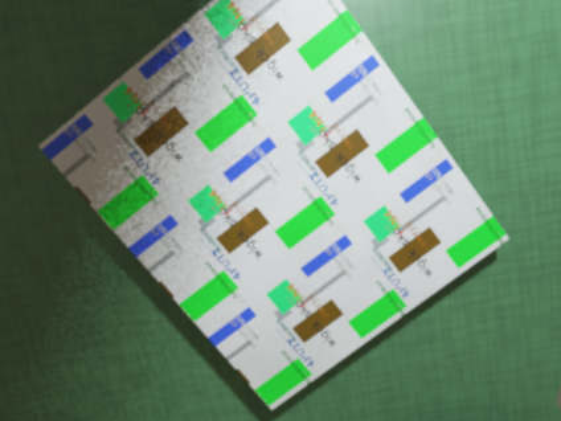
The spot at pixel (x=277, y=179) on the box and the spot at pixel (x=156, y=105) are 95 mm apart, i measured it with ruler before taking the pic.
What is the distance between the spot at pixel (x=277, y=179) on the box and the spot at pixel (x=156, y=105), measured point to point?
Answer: 95 mm
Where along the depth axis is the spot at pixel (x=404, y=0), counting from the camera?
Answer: 364 mm
